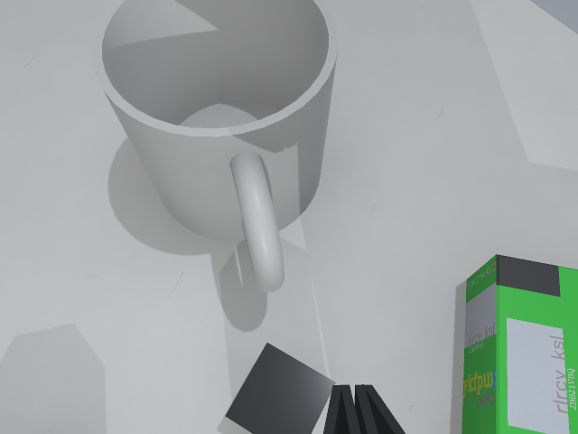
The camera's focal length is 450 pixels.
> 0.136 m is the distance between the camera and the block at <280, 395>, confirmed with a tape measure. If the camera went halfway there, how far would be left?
0.068 m.
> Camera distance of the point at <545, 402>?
Roughly 0.132 m.
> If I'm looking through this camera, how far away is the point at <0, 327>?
Roughly 0.169 m.
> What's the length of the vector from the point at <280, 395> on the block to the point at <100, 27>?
Roughly 0.126 m.
